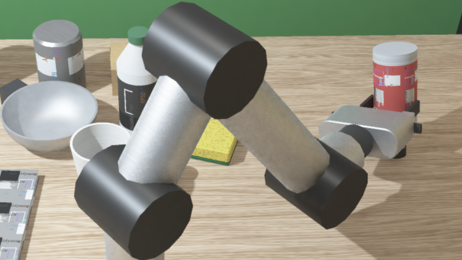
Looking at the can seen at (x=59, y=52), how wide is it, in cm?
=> 7.1
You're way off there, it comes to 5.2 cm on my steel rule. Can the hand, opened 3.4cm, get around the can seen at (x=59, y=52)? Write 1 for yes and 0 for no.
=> 0
